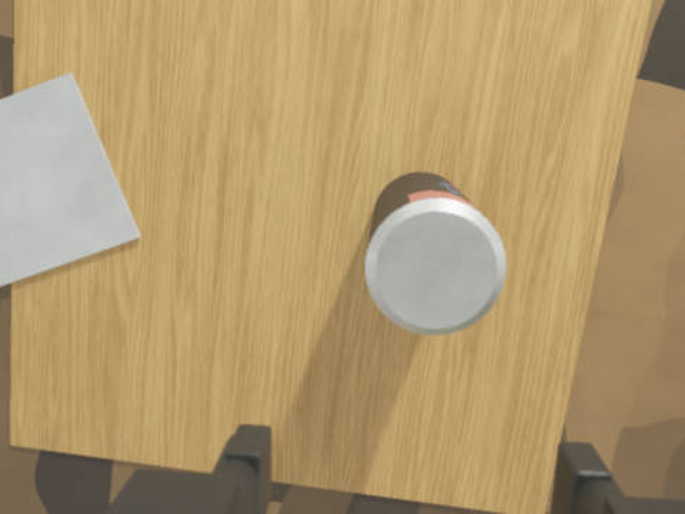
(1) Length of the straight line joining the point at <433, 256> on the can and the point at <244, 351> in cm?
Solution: 19.1
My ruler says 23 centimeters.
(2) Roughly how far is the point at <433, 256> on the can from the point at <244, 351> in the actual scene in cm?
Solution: 23
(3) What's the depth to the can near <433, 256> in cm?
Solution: 28.6
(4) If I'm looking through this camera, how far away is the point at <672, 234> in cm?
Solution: 43.8
